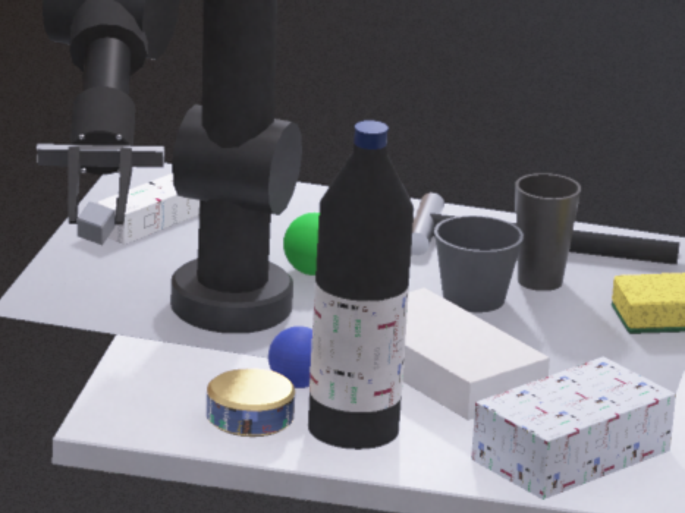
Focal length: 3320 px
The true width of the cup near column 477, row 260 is 0.08m.
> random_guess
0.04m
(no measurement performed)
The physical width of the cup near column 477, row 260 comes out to 0.08m.
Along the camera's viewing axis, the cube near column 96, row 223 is 2.98m out.
